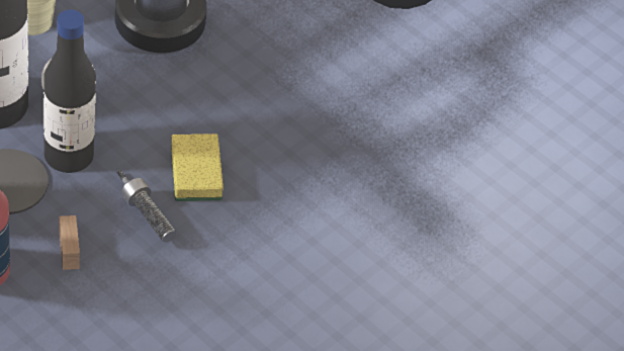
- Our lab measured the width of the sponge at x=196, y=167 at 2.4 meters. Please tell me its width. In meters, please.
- Roughly 0.06 meters. The 2.4 meters figure must have the wrong number or unit.
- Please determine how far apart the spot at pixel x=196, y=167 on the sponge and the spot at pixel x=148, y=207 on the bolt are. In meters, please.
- 0.08 meters
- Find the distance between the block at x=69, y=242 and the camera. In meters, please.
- 2.38 meters
